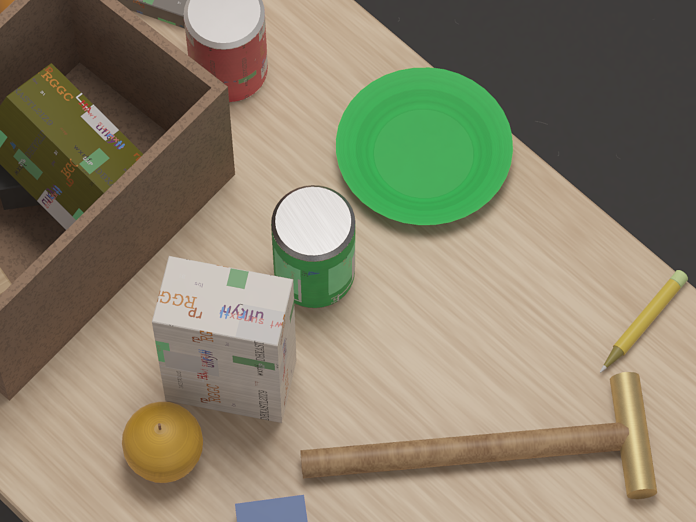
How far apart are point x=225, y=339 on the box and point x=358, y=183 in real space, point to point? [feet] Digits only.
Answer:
1
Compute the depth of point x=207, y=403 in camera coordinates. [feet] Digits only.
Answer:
7.3
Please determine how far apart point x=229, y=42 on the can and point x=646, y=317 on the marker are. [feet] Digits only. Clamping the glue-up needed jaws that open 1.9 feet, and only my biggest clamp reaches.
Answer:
1.5
